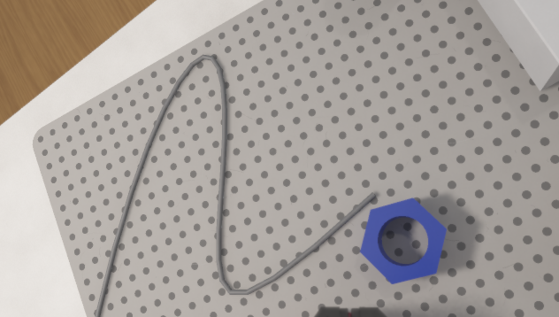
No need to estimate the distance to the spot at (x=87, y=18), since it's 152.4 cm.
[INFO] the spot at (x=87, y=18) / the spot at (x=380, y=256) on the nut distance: 146.7 cm
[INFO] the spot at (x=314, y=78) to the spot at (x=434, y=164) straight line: 8.5 cm
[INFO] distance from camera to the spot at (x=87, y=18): 152.4 cm
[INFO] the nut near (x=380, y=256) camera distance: 26.4 cm
